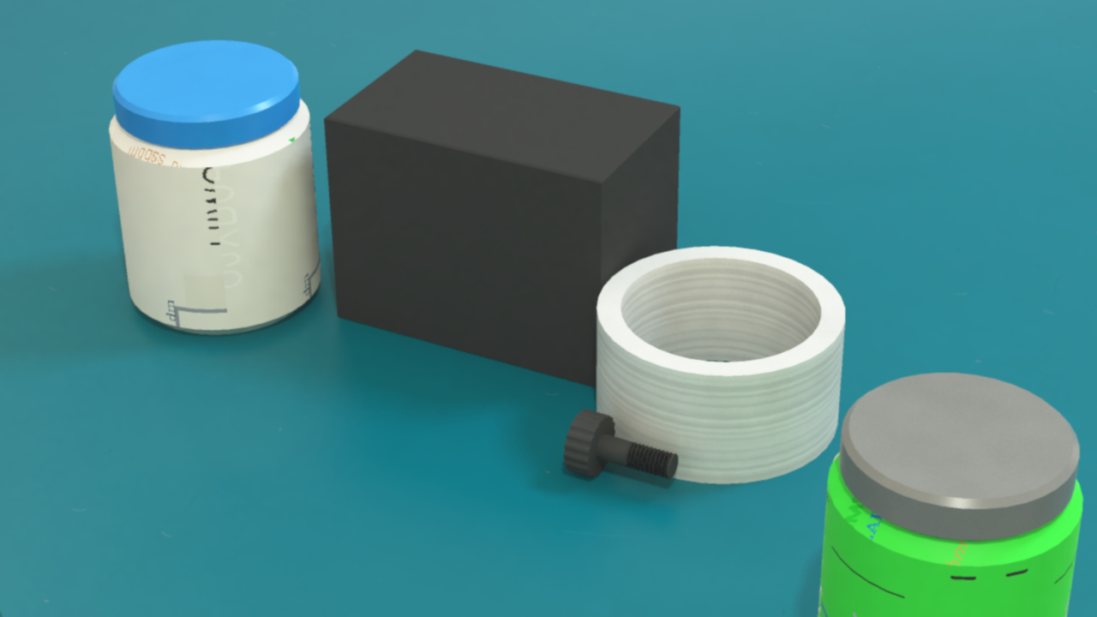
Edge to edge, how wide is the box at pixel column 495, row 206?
about 13.8 cm
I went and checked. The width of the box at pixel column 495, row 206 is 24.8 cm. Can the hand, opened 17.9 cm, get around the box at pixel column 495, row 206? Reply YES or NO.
NO
